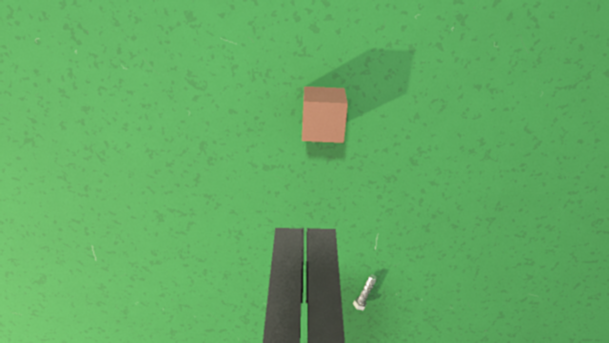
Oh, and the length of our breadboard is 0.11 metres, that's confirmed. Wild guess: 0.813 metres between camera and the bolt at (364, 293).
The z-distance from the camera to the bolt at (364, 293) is 0.339 metres.
